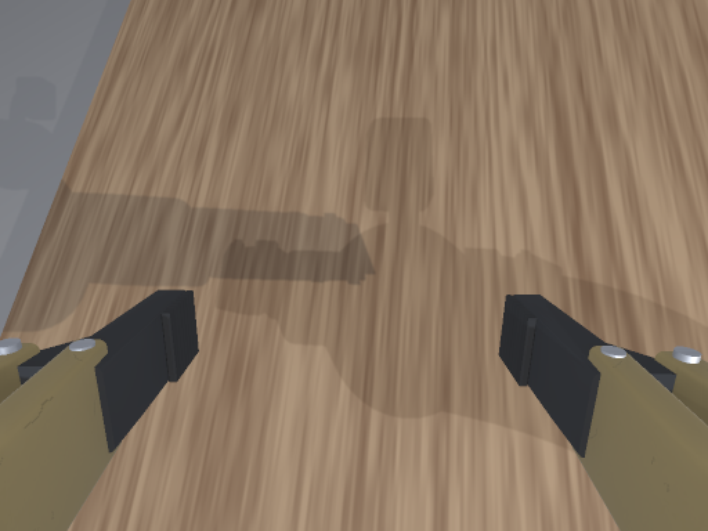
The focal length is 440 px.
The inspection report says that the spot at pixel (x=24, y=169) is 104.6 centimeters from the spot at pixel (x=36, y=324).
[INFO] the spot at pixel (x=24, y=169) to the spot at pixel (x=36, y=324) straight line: 104.6 centimeters
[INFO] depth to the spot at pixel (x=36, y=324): 18.7 centimeters
